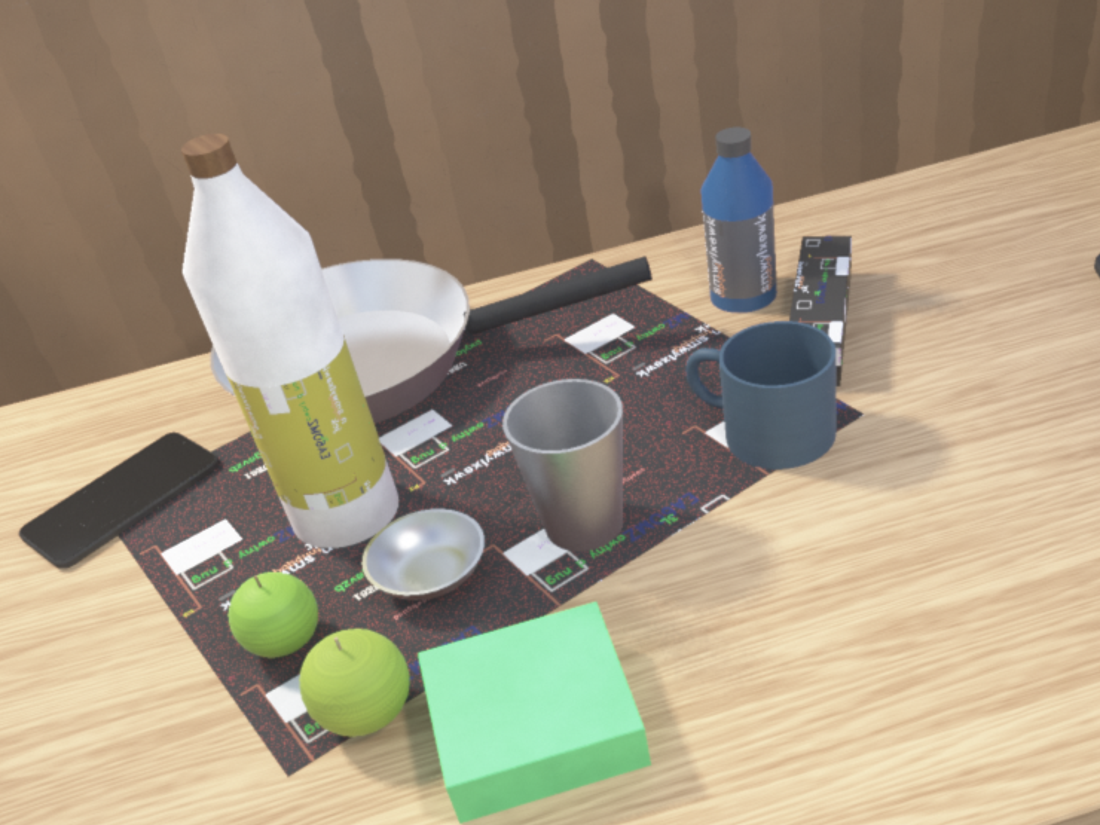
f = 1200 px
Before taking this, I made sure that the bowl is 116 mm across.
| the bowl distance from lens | 1174 mm |
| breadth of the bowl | 116 mm |
